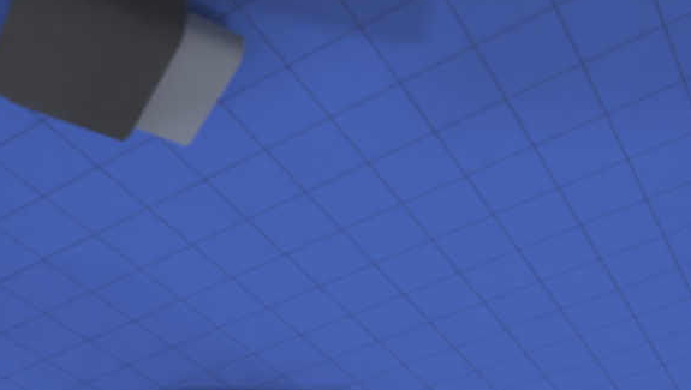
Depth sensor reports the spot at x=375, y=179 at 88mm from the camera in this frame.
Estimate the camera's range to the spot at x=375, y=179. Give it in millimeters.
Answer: 88mm
